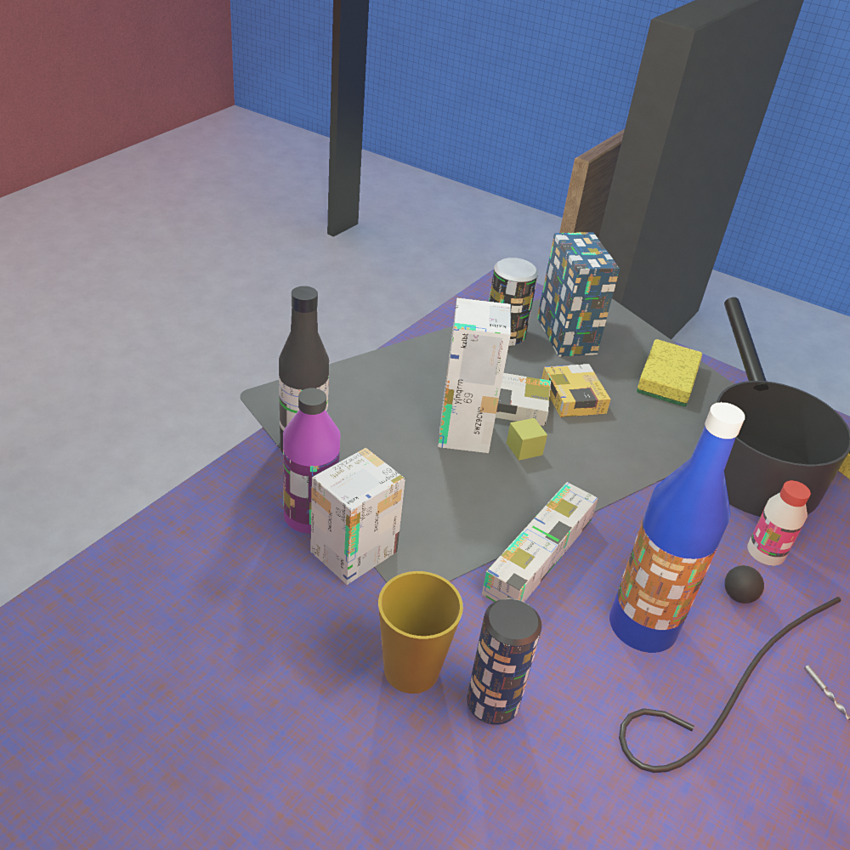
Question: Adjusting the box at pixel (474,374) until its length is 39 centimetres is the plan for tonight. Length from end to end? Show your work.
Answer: Depth ≈ 113.7 cm
Endpoints: (465, 449), (485, 302)
Size in pixels = √((485 − 465)² + (449 − 302)²) = 148 px
Focal length ≈ 890 px
True size = depth × size in pixels ÷ focal length = 113.7 × 148 ÷ 890 = 18.9 cm
